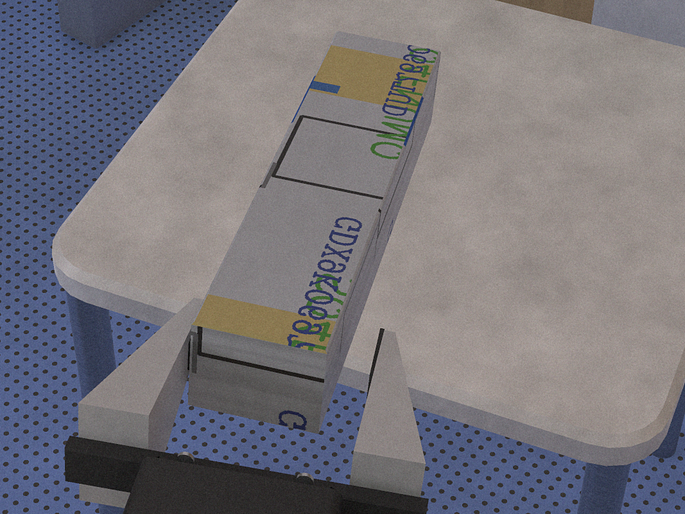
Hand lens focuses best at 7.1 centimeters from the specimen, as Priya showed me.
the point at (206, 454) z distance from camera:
158.9 centimeters
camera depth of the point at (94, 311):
115 centimeters
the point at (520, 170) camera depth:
119.5 centimeters
